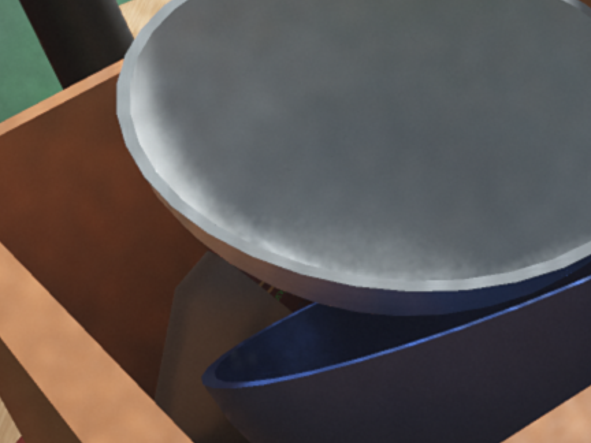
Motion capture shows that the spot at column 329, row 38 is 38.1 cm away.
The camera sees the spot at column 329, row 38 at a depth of 38.1 cm.
